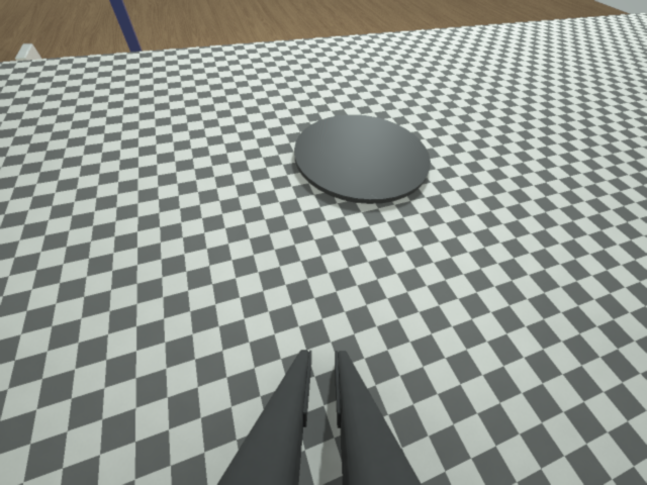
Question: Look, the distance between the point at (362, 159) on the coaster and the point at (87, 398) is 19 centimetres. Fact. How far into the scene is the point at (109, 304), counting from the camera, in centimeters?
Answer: Approx. 13.9 cm

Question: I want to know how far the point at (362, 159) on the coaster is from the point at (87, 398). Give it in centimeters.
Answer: 19 cm

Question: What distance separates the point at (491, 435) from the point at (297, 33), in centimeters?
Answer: Approx. 301.3 cm

